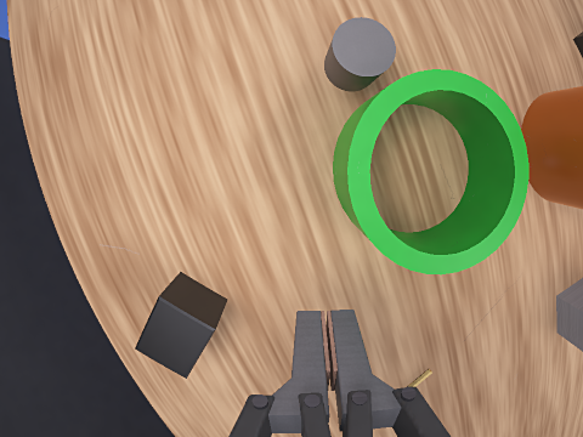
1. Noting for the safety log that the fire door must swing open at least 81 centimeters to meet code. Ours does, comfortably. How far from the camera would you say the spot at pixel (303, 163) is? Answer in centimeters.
18.4
